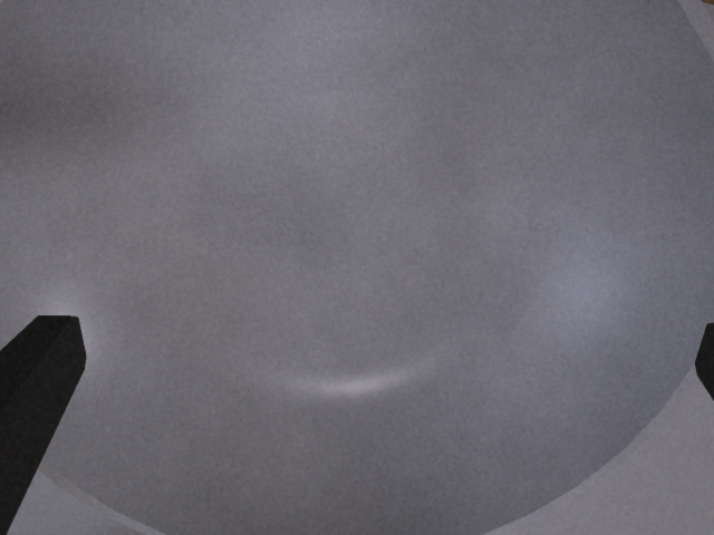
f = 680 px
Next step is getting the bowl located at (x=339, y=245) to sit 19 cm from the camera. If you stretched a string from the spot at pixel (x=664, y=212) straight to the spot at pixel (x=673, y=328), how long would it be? Looks like 3 cm.
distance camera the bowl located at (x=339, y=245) I'd estimate 17 cm.
